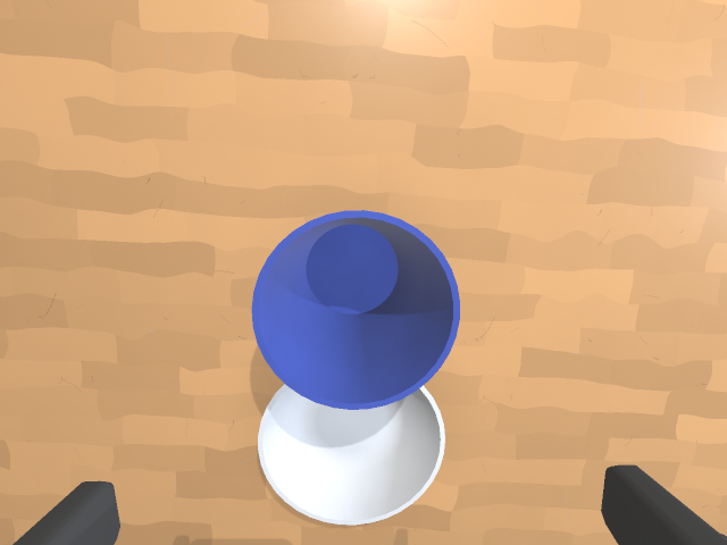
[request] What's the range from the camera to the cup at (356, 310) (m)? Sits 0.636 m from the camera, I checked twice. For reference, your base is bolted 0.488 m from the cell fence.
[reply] 0.636 m
